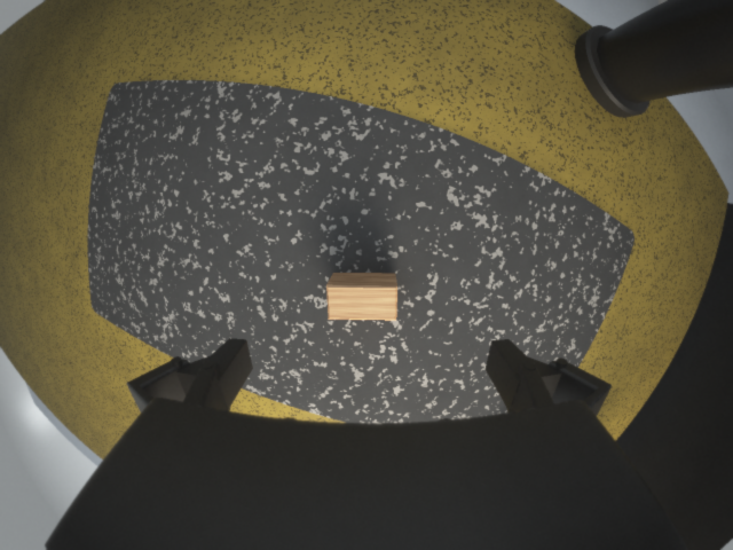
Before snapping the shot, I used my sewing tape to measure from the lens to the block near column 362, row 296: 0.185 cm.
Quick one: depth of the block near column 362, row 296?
Roughly 0.185 m. The 0.185 cm figure must have the wrong number or unit.

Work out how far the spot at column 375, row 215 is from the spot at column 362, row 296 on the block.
0.059 m

